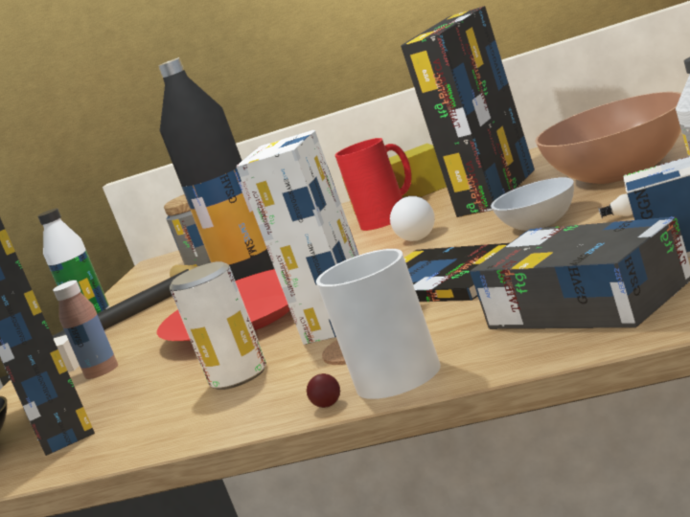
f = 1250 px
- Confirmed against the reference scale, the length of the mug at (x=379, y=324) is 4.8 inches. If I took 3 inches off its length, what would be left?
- 1.8 inches
